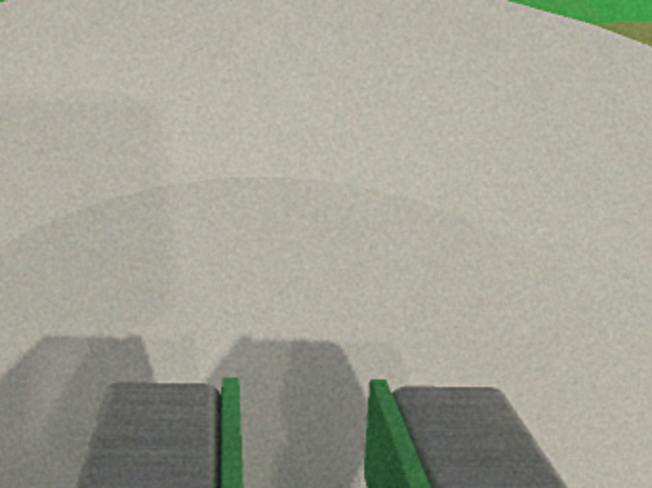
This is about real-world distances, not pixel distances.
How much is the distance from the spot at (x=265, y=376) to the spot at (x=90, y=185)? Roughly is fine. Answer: That's roughly 5 cm.
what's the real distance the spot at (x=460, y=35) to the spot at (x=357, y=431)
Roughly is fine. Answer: ~9 cm
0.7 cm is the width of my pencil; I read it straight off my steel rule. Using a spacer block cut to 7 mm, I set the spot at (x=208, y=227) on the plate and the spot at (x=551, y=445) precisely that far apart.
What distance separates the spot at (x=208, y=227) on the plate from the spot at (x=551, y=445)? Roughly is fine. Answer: I think there's been a mix-up: it looks like 7 cm, not 7 mm.
